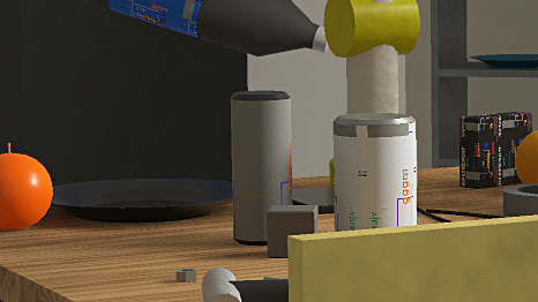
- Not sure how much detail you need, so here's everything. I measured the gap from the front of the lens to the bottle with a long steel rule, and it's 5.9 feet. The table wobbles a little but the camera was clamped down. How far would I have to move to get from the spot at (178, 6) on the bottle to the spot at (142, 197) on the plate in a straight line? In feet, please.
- 1.1 feet
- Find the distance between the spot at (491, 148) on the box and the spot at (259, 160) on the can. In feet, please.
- 1.1 feet
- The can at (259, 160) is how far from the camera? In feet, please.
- 4.3 feet
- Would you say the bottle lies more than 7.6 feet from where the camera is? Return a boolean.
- false
